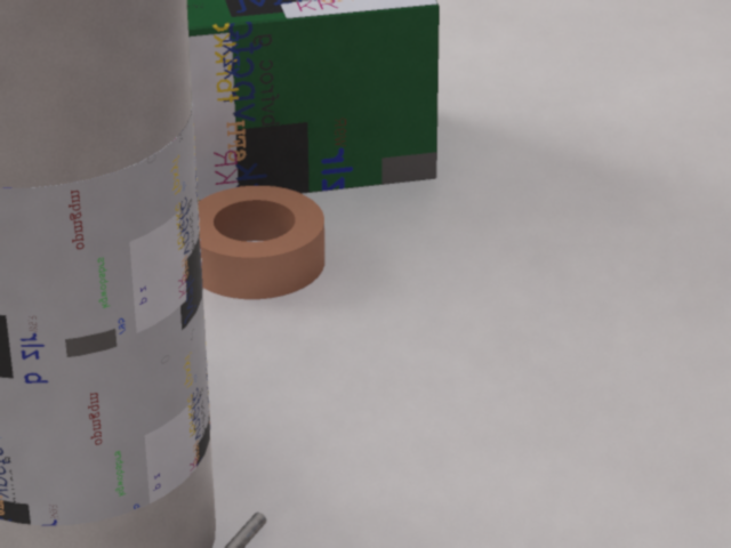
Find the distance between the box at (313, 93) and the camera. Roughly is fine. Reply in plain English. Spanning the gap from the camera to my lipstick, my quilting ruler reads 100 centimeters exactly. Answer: Maybe 82 centimeters.
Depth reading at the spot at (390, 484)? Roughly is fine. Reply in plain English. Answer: It's 68 centimeters away.
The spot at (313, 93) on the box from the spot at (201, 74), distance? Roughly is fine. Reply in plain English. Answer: It comes to 5 centimeters.
